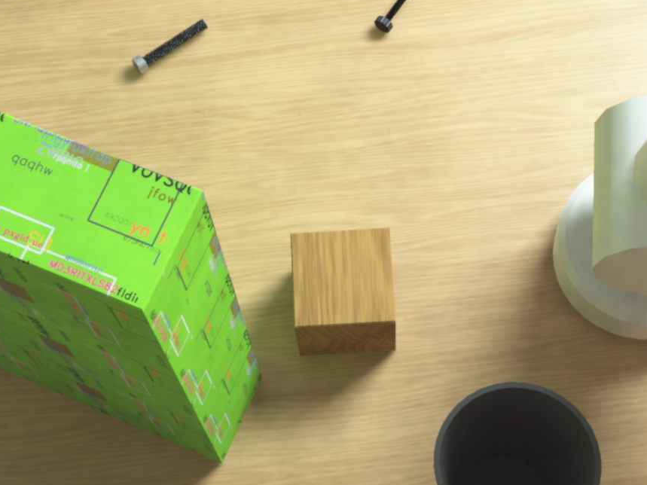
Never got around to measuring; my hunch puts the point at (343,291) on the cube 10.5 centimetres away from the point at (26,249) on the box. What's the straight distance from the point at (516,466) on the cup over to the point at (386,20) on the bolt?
29.9 centimetres
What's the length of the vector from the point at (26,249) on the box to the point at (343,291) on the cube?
26.8 centimetres
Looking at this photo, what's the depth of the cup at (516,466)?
82.9 centimetres
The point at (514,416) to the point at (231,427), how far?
16.5 centimetres
